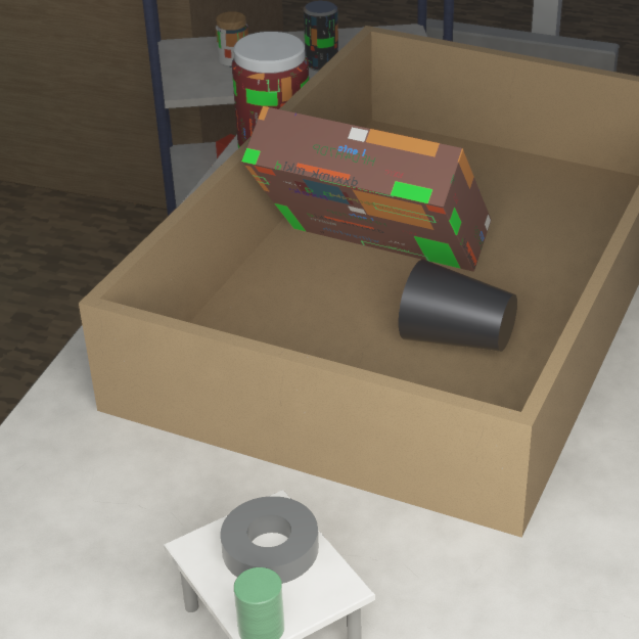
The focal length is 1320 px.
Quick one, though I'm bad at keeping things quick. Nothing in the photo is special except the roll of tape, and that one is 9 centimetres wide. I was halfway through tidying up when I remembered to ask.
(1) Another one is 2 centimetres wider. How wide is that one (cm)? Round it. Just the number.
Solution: 11
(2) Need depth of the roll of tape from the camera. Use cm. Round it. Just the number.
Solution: 122
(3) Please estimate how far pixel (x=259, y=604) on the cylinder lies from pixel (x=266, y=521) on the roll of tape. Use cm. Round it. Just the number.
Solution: 14
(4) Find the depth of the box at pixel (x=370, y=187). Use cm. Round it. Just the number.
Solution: 153
